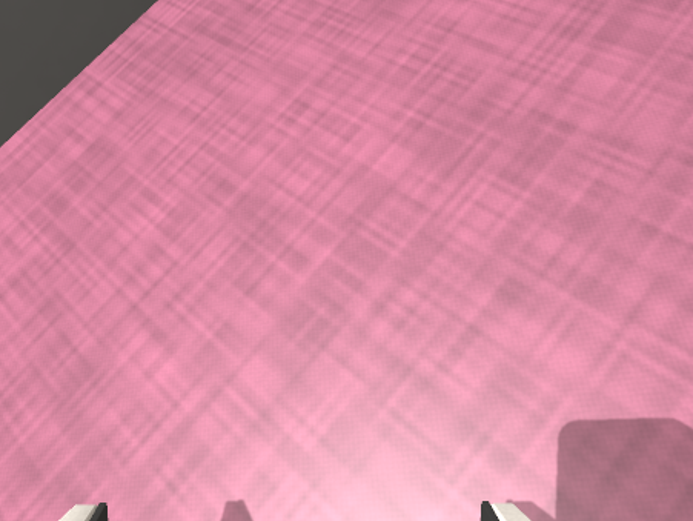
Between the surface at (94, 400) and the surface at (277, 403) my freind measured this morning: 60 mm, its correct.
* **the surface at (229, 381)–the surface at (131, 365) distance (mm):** 35
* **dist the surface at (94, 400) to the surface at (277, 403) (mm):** 60
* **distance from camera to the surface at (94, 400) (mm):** 174
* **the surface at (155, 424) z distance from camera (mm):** 166
